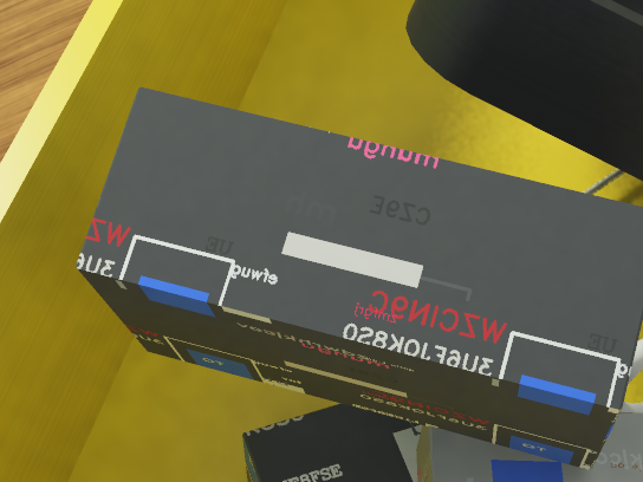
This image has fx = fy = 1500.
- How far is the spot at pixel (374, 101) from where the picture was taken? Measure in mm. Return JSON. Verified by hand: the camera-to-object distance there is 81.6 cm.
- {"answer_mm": 816}
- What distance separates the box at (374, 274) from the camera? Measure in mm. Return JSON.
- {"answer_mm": 482}
